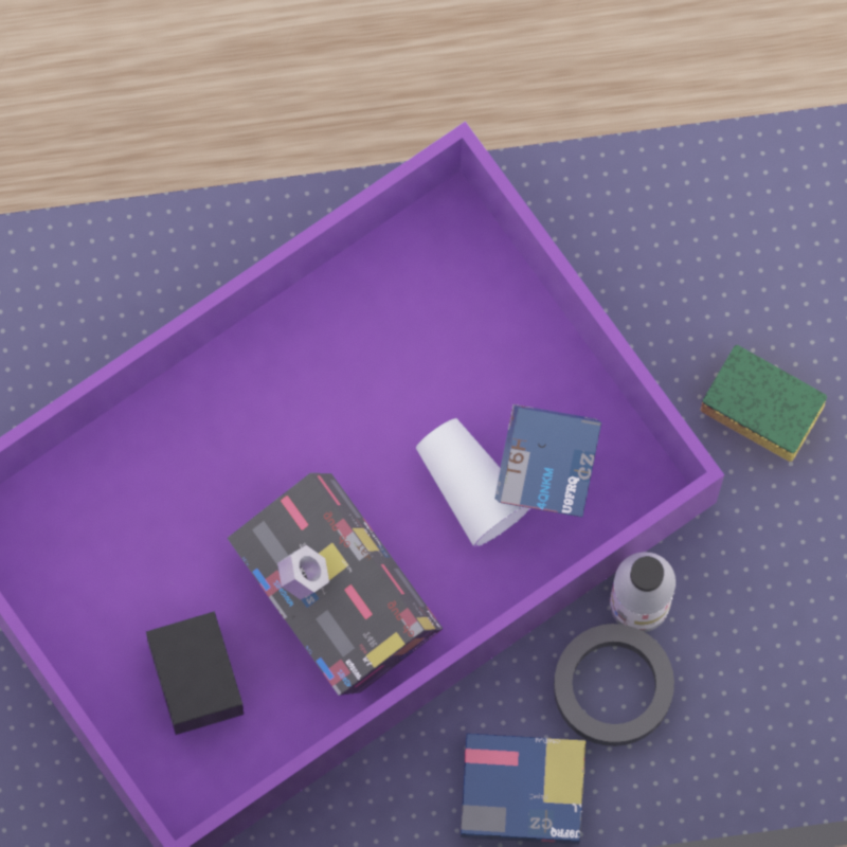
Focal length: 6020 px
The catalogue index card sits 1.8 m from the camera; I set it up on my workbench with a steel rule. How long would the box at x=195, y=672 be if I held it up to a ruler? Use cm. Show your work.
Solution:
Depth ≈ 540.1 cm
Opposite edges: (179, 622), (210, 723)
Span in the image = √((210 - 179)² + (723 - 622)²) = 106 px
True span = depth × span in the image / focal length = 540.1 × 106 / 6020 = 9.5 cm
